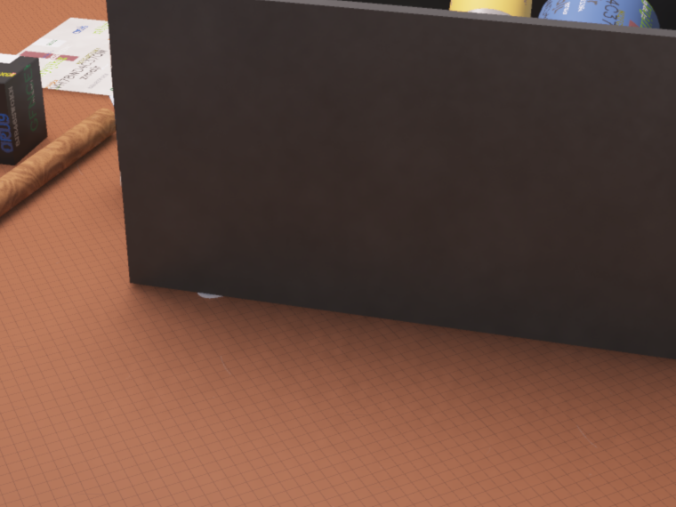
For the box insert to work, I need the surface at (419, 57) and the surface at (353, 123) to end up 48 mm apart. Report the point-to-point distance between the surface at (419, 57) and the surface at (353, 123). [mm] 64 mm
